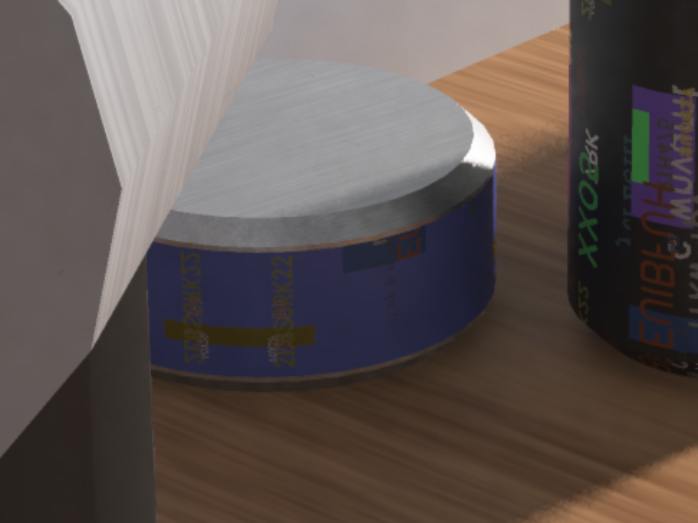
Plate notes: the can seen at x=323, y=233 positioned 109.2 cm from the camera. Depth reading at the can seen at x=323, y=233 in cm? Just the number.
109.2
